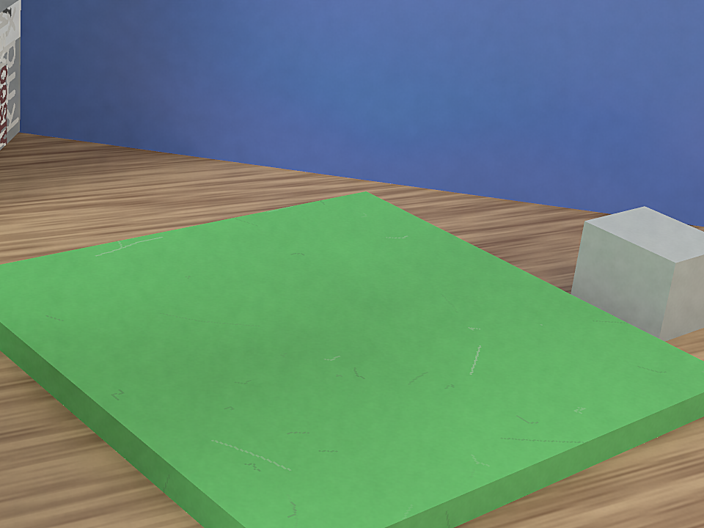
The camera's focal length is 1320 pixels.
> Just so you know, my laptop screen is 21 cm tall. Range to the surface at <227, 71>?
Around 32.8 cm.
